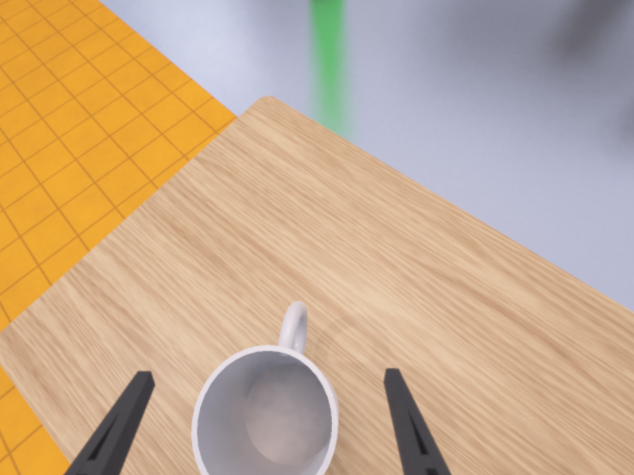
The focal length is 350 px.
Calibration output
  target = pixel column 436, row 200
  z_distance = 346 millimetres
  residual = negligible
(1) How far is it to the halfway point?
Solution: 173 millimetres
